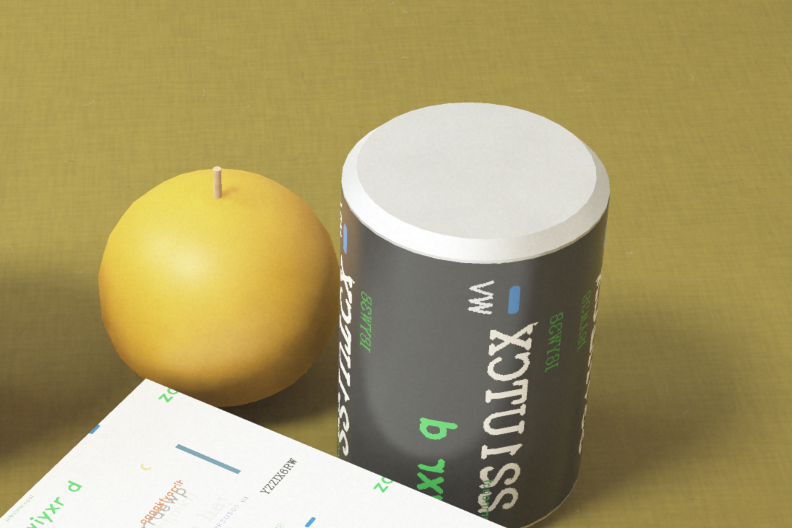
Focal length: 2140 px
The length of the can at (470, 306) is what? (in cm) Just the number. 11.4
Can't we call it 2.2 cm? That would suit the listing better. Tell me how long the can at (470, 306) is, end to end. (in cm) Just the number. 11.4
